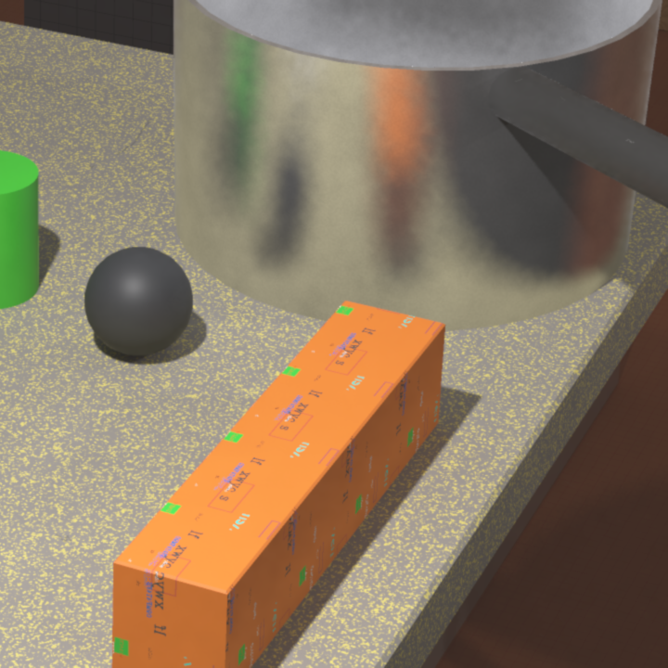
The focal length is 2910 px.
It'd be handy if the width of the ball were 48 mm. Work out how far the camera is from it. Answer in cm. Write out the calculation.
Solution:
True span: about 4.2 cm
Endpoints: (84, 301), (192, 301)
Apparent span = 192 - 84 = 108 px
Distance = focal length * true span / apparent span = 2910 * 4.2 / 108 = 113.2 cm
